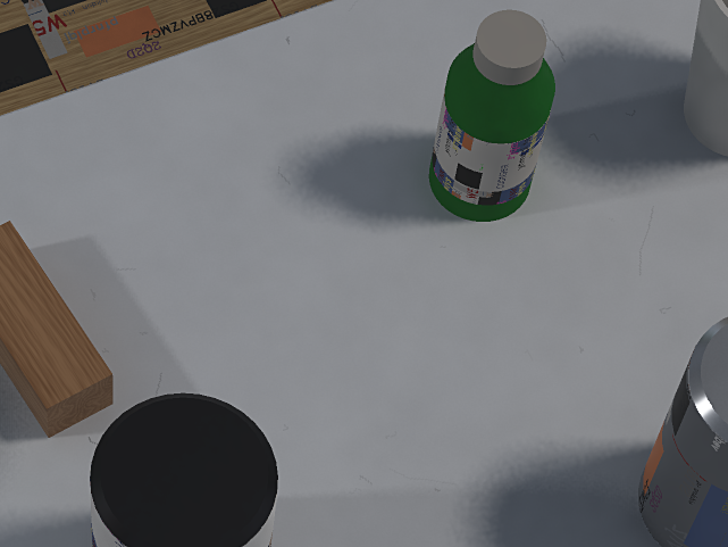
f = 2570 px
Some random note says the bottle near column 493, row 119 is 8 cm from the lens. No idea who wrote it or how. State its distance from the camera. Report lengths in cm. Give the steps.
Actual size ≈ 4.7 cm
Edge pixels: (442, 102), (545, 128)
Apparent size = √((545 − 442)² + (128 − 102)²) = 106 px
Depth = focal length × actual size ÷ apparent size = 2570 × 4.7 ÷ 106 = 114.0 cm
